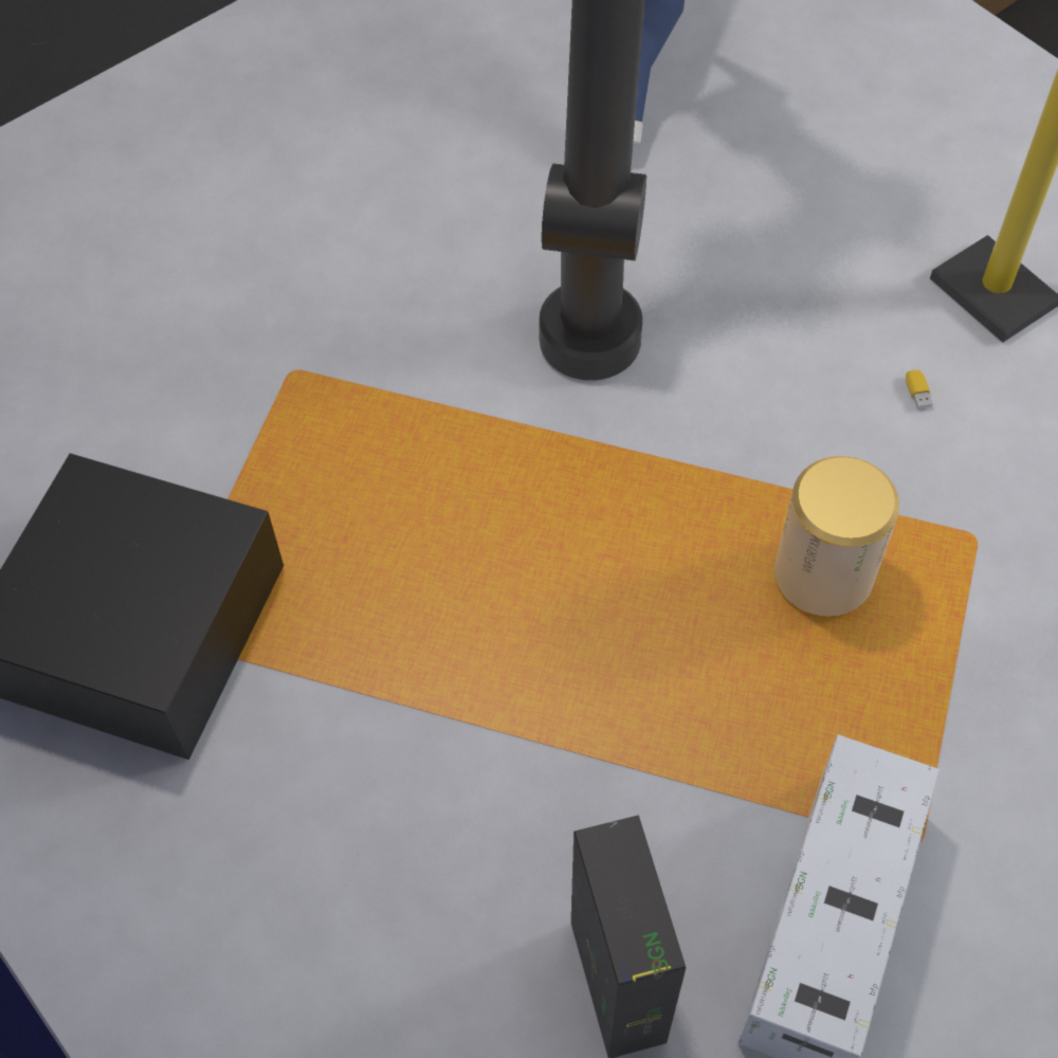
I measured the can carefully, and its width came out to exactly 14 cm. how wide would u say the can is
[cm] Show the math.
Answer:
Actual size ~ 14.0 cm (given)
No estimate is needed, so the answer is 14.0 cm.
